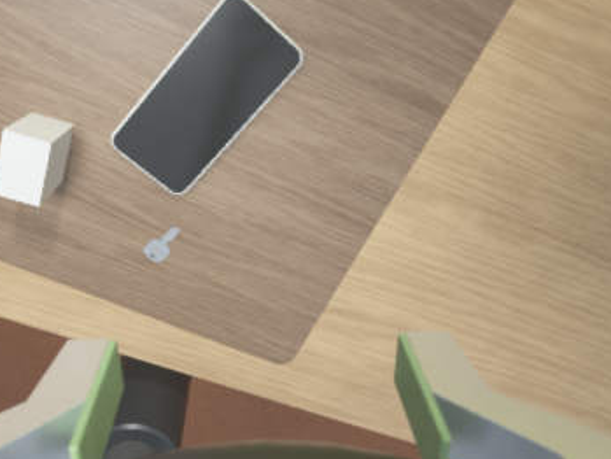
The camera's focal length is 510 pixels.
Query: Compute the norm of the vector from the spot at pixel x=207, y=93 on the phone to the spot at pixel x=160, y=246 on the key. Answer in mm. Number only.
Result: 141
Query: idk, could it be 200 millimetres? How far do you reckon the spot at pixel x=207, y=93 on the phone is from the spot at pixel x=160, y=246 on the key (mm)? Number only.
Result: 141
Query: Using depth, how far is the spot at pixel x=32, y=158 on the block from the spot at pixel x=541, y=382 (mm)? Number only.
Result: 510
